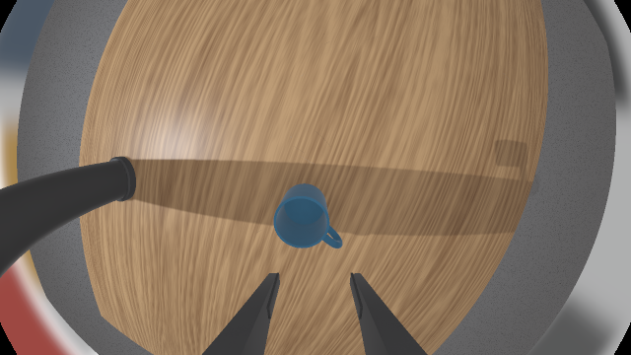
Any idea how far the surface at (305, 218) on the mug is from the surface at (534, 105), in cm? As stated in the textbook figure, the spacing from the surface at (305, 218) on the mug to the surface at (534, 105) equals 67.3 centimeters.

67.3 centimeters

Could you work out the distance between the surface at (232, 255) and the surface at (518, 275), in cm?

~243.9 centimeters

